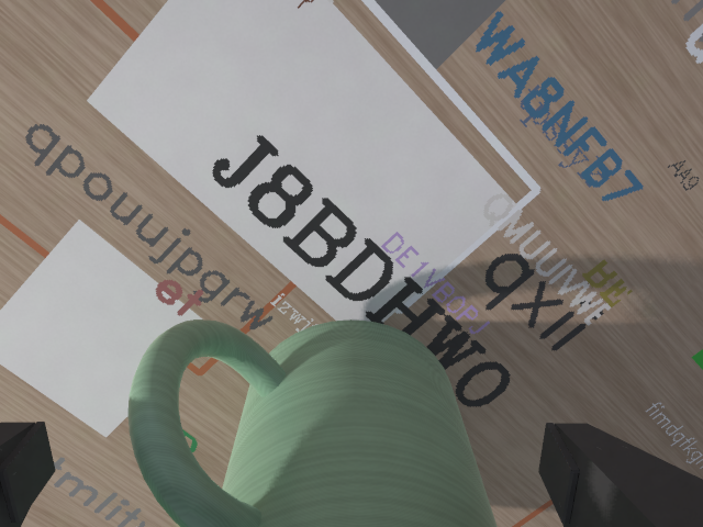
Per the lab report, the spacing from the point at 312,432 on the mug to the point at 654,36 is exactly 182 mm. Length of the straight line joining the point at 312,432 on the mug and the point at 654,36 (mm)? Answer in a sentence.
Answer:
It comes to 182 mm.
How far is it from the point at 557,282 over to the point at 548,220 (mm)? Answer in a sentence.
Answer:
I get 28 mm.
